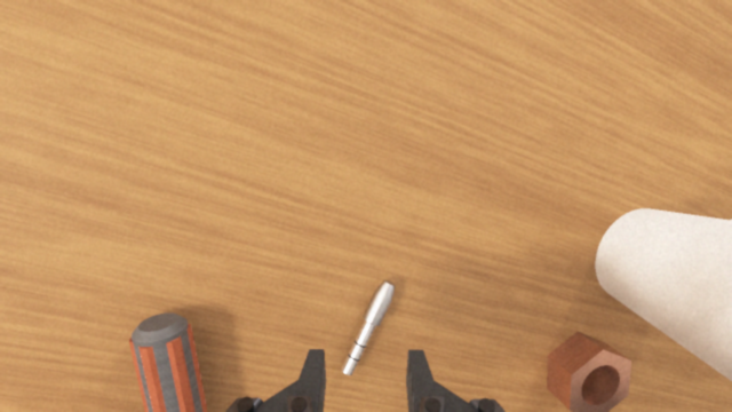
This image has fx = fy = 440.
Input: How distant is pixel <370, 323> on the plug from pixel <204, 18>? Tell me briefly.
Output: Straight-line distance, pixel <370, 323> on the plug to pixel <204, 18>: 0.152 m.
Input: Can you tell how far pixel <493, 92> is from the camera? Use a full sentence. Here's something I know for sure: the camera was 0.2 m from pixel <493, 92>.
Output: Pixel <493, 92> is at a depth of 0.2 m.
